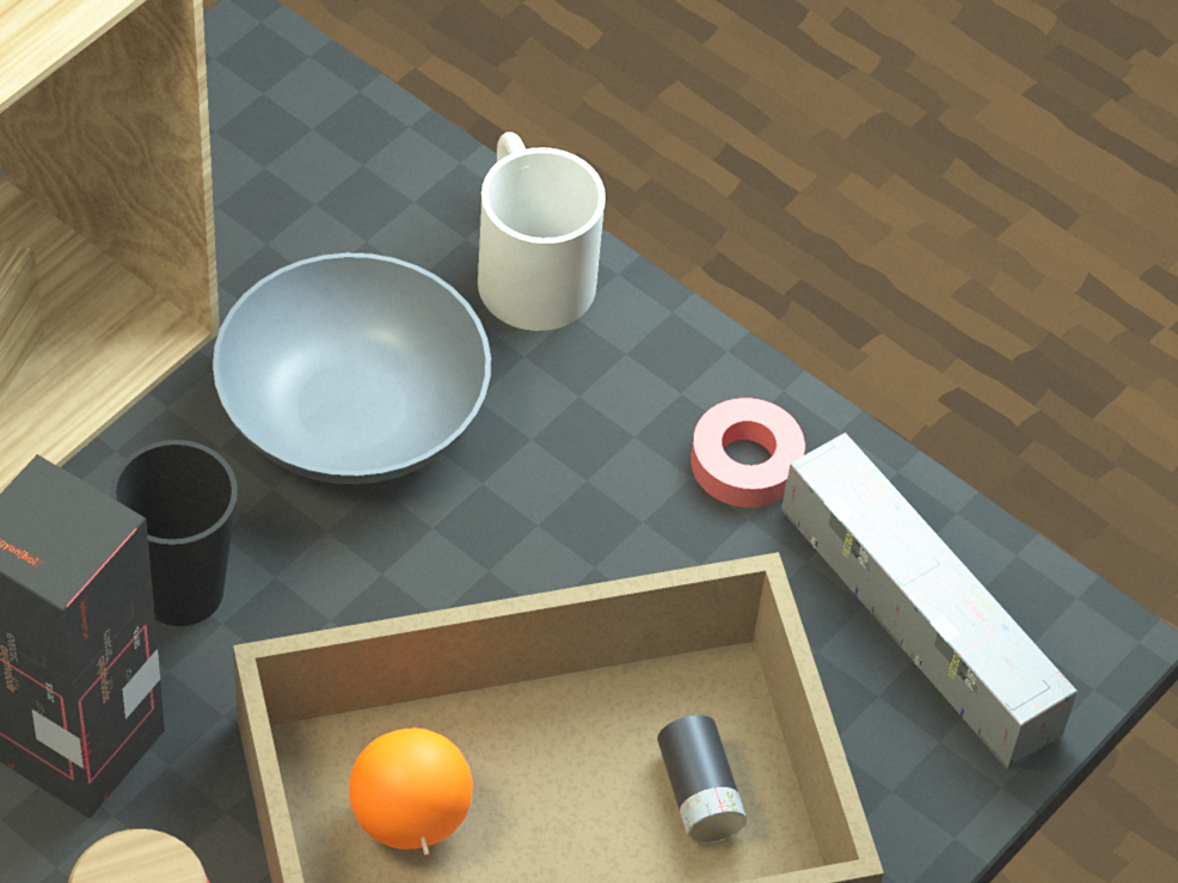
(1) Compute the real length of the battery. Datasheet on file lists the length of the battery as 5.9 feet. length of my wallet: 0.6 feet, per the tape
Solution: I think there's been a mix-up: it looks like 0.2 feet, not 5.9 feet.
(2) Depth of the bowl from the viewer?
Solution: 6.6 feet.
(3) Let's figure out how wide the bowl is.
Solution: 0.5 feet.
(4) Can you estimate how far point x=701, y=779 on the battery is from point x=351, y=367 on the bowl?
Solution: 1.2 feet.
